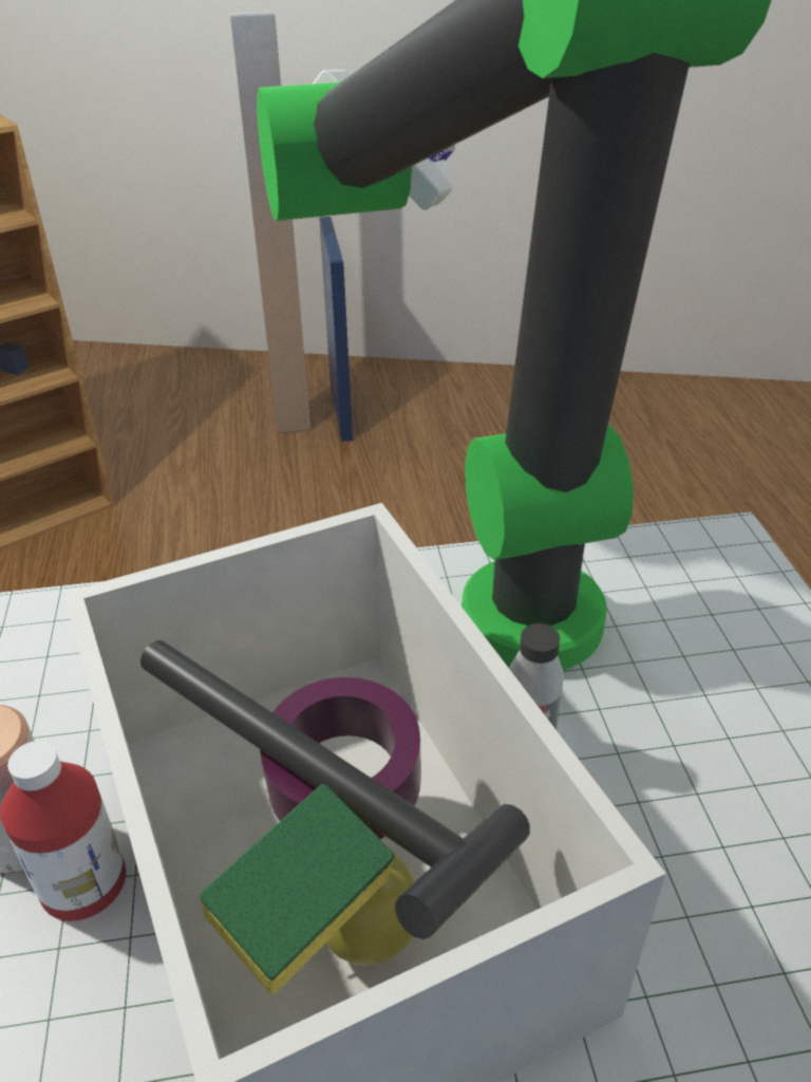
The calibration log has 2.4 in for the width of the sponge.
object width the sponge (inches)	2.4
